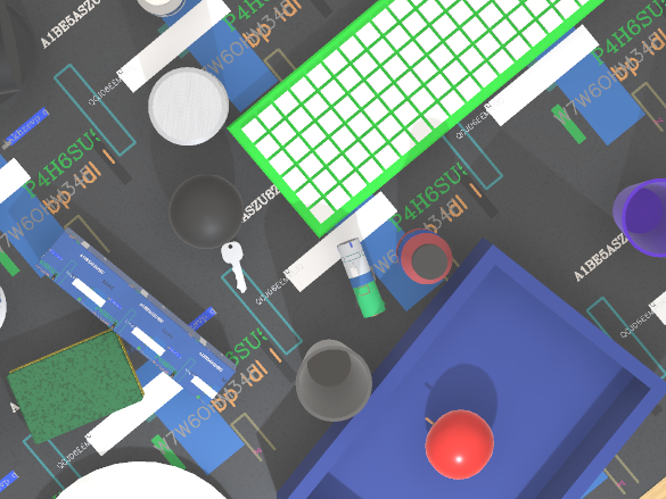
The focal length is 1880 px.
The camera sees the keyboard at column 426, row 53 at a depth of 6ft.
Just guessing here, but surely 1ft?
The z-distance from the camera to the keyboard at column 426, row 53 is 6ft.
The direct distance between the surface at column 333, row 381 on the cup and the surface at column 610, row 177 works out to 1ft.
